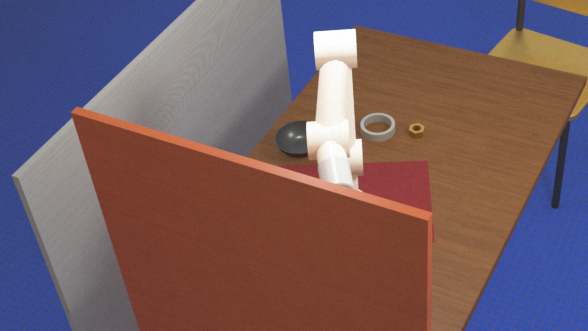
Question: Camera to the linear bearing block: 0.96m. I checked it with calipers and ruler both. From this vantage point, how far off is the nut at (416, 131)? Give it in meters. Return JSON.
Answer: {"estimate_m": 2.54}

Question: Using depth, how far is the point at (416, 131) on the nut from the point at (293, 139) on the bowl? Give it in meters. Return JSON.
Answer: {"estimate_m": 0.33}

